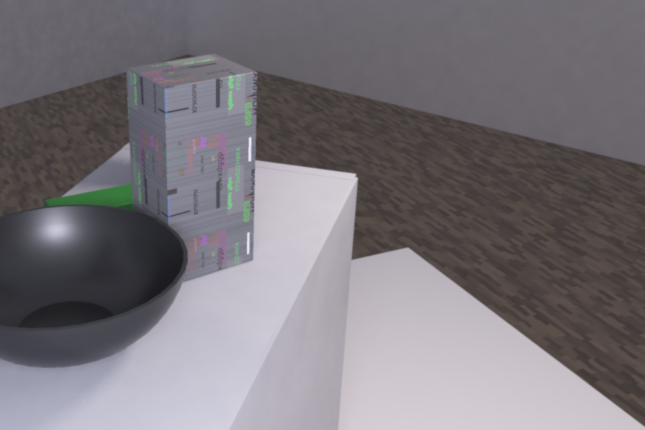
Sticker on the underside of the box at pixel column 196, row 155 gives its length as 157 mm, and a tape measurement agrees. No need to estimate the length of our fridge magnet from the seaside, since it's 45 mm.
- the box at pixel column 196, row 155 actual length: 157 mm
